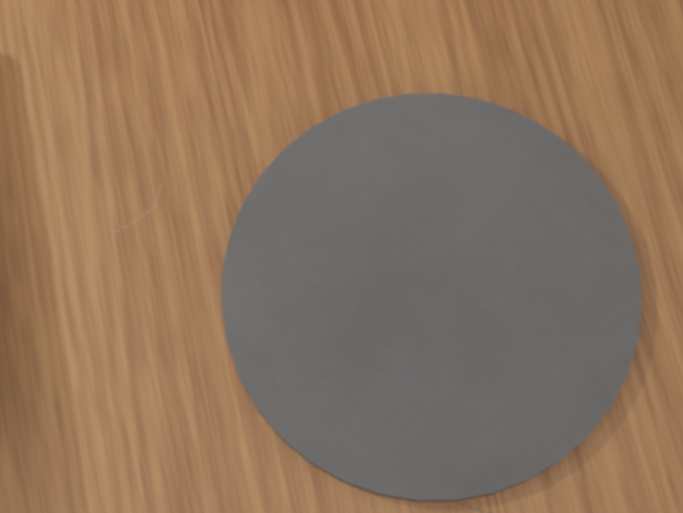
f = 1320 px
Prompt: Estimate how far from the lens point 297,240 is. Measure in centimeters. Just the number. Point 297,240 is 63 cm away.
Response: 63

